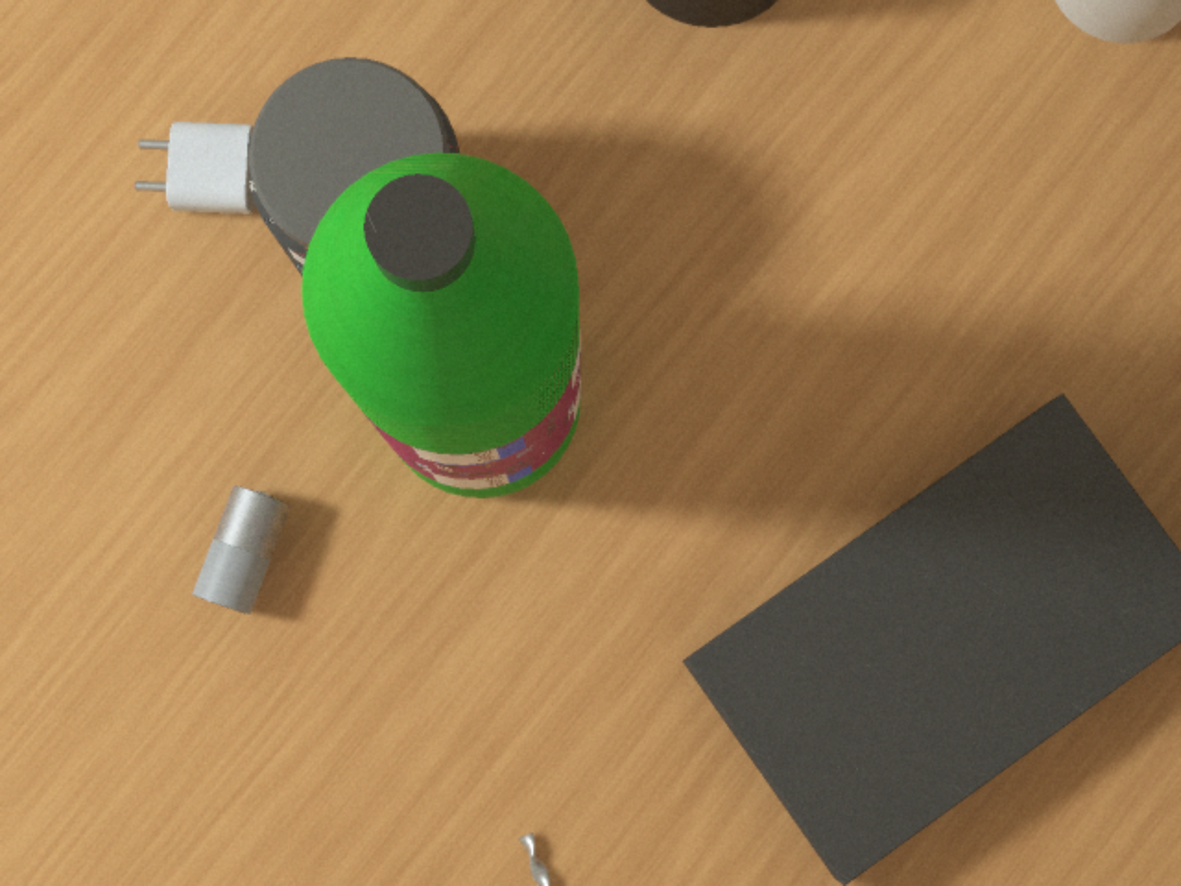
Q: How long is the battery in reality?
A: I'd say 5 cm.
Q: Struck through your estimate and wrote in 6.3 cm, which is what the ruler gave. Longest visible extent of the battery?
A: 6.3 cm.
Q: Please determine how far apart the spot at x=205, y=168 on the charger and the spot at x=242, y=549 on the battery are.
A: Straight line: 20.9 cm.
